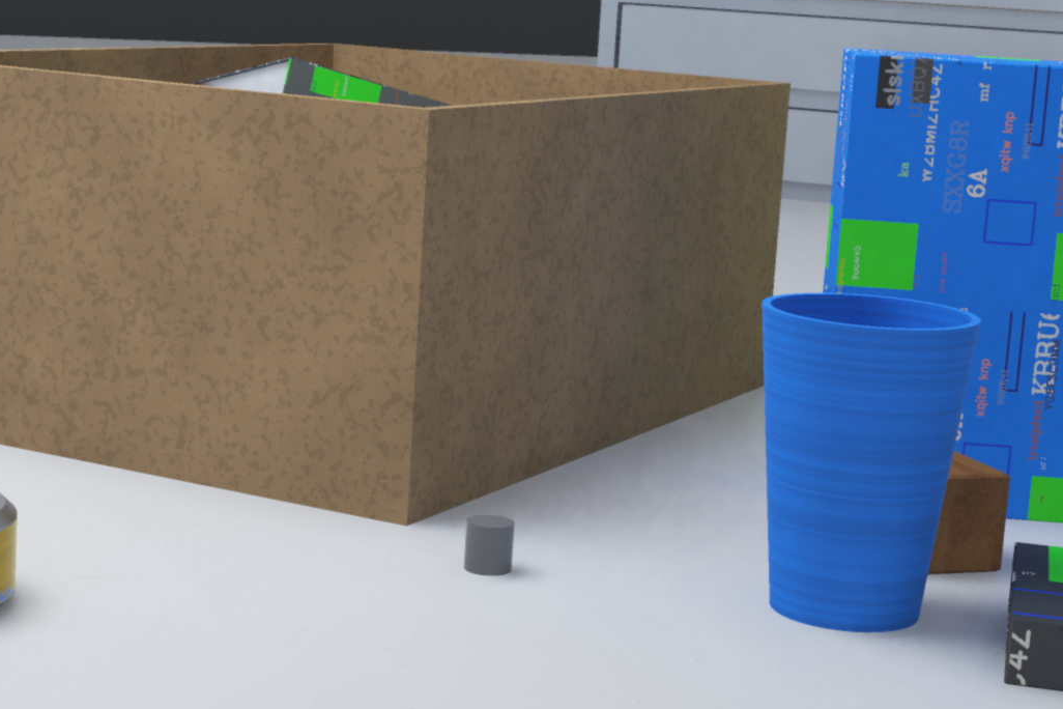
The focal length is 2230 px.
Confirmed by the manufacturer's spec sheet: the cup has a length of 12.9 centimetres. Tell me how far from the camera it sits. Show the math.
True span = 12.9 cm (as stated)
Edges: (871, 295), (871, 631)
Apparent span = 631 − 295 = 336 px
Depth = focal length × true span ÷ apparent span = 2230 × 12.9 ÷ 336 = 85.6 cm
